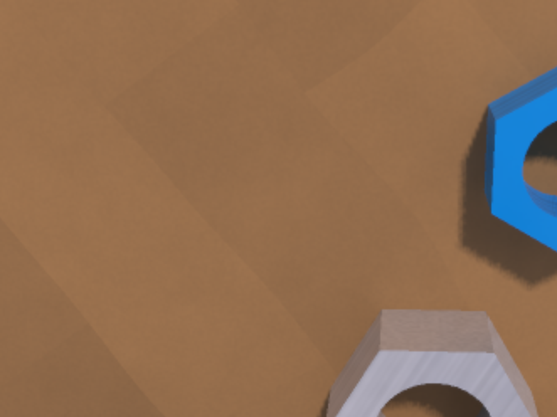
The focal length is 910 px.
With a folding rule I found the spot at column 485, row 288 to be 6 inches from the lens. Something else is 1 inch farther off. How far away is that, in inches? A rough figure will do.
7 inches
